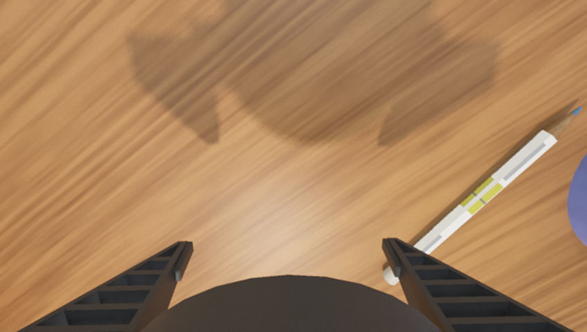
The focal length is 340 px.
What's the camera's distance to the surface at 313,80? 17 cm.
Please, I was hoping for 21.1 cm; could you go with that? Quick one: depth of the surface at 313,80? 17 cm.
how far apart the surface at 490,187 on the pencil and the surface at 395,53 8.6 cm.
